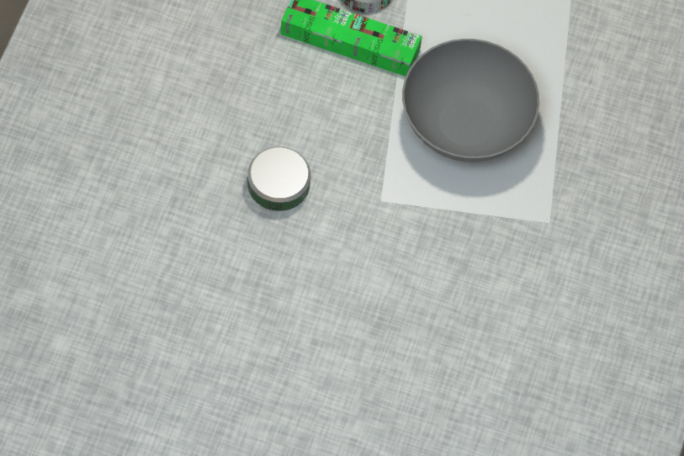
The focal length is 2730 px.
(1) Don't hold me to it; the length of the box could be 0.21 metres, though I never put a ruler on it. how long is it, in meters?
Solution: It's about 0.2 metres long.
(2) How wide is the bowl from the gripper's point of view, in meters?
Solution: About 0.19 metres.
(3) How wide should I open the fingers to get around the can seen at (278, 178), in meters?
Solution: Around 0.08 metres across.
